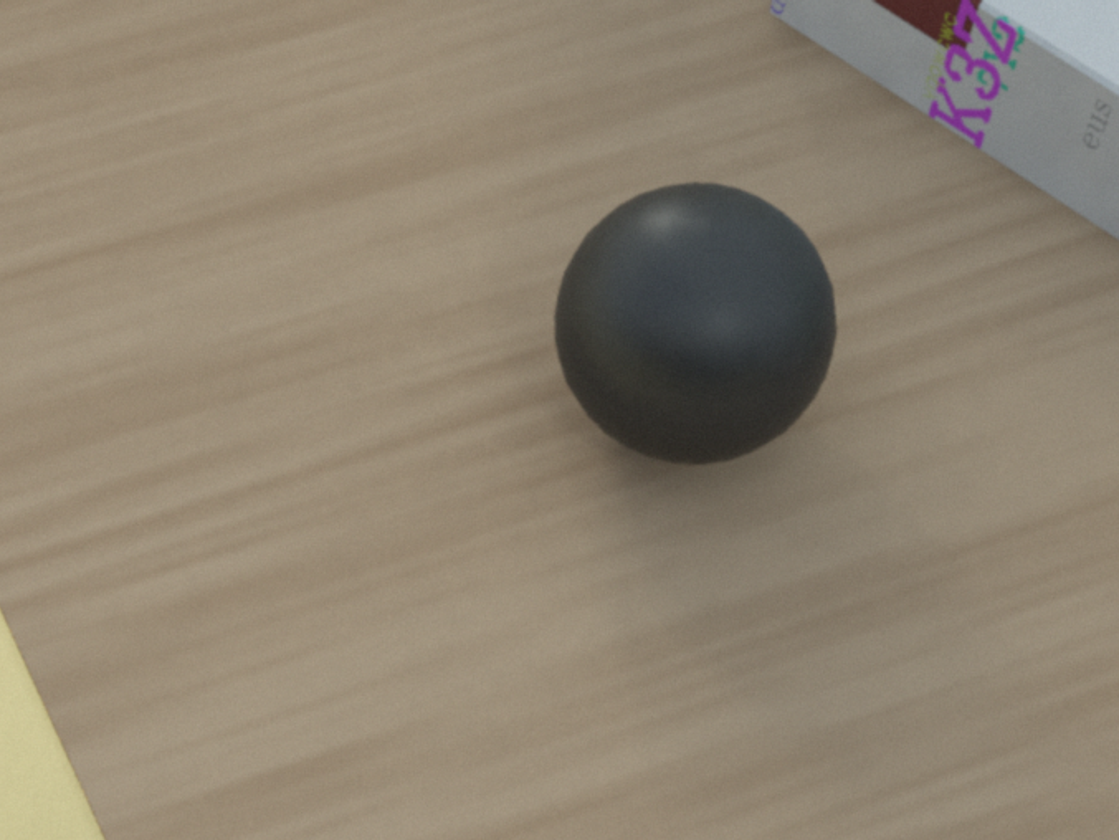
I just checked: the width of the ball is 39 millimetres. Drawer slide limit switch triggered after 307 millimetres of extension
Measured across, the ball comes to 39 millimetres.
